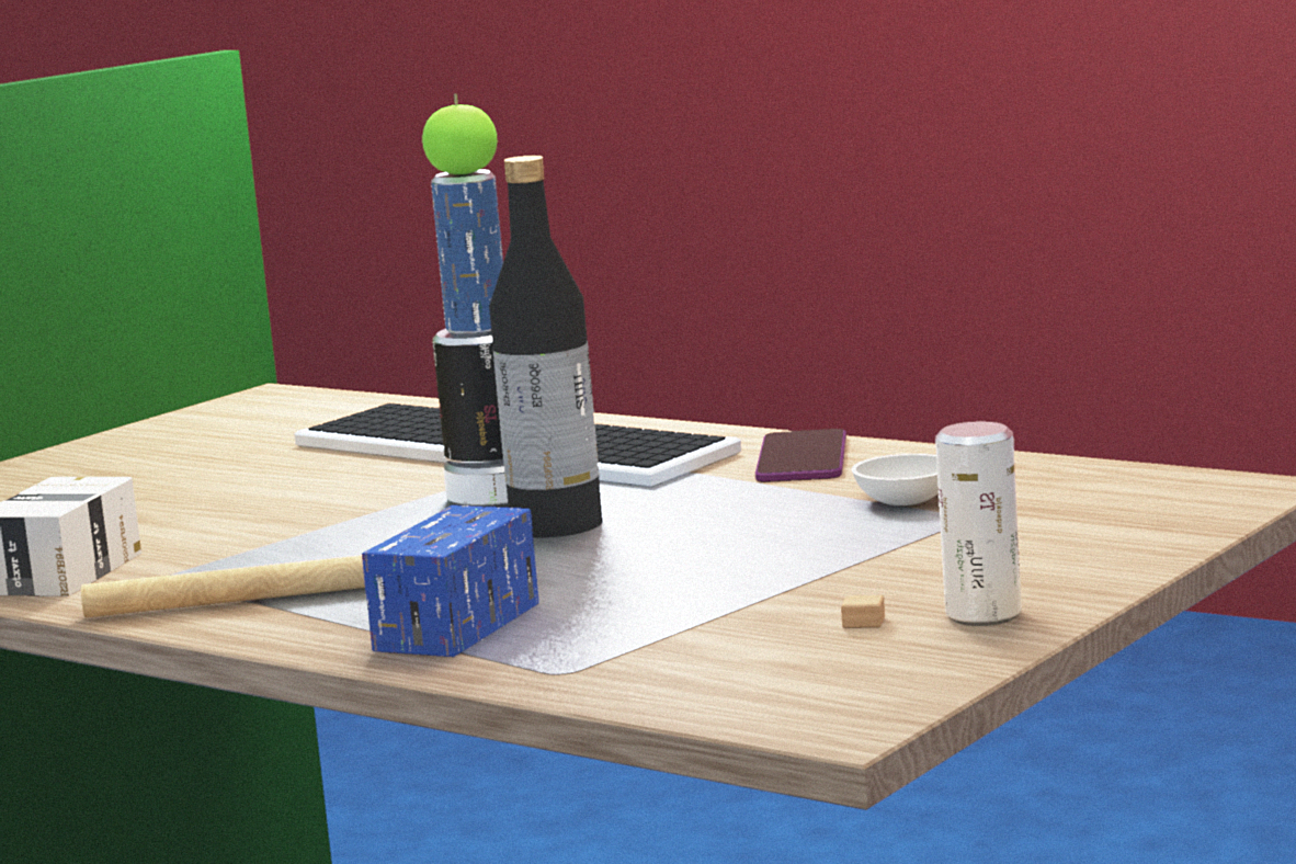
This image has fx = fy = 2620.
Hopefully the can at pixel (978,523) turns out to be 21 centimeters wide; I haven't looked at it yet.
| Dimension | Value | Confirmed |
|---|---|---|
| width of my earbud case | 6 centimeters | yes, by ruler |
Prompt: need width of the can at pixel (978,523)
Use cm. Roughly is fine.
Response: The width across the can at pixel (978,523) works out to 5 centimeters.

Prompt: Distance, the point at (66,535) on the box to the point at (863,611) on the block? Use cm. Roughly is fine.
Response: The distance from the point at (66,535) on the box to the point at (863,611) on the block is 65 centimeters.

